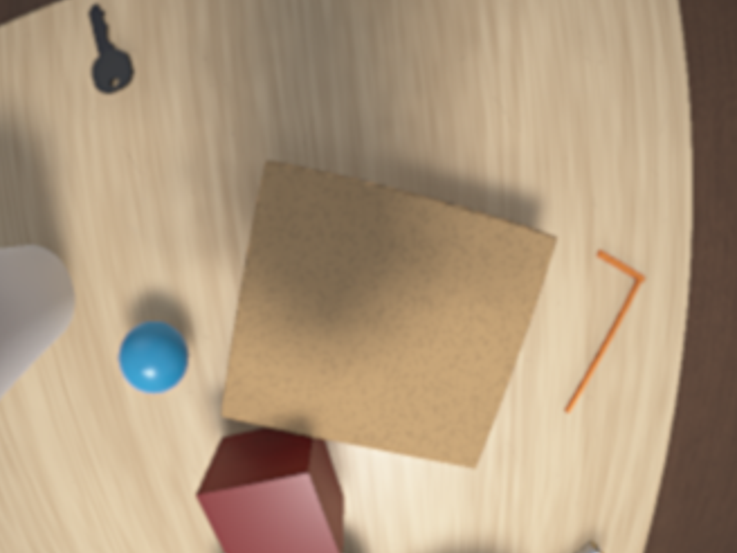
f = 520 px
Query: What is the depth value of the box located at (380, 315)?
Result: 19.9 cm
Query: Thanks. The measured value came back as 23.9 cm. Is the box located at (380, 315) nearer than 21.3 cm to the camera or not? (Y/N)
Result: N
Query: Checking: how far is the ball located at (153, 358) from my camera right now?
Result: 23.4 cm
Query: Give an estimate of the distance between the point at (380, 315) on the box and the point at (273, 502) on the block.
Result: 10.2 cm
